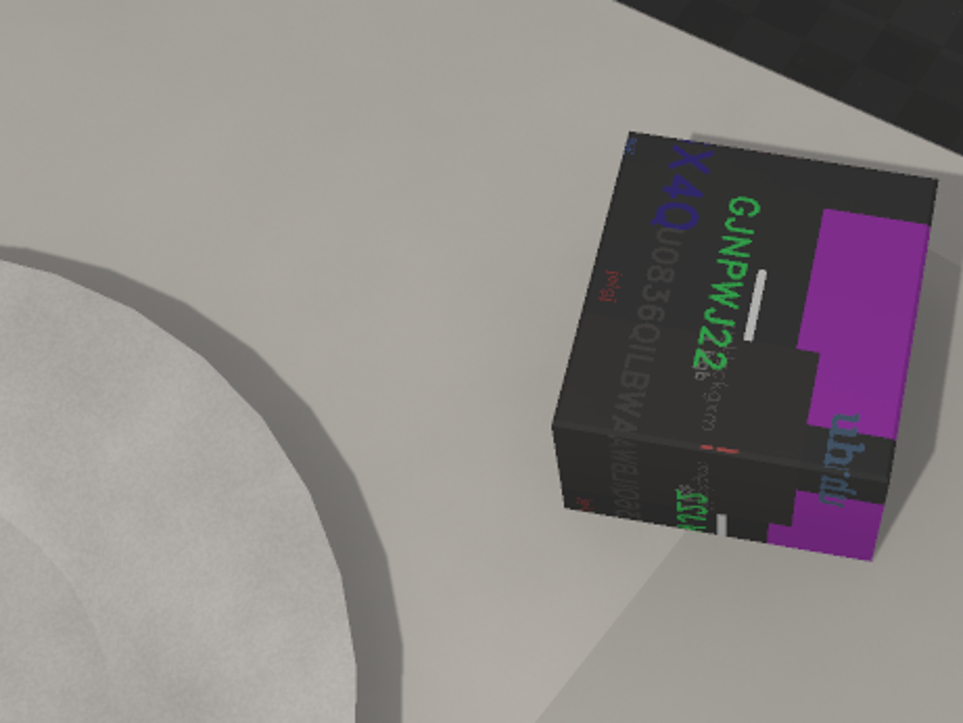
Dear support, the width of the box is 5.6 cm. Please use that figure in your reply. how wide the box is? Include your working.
Real size ≈ 5.6 cm (given)
No estimate is needed, so the answer is 5.6 cm.
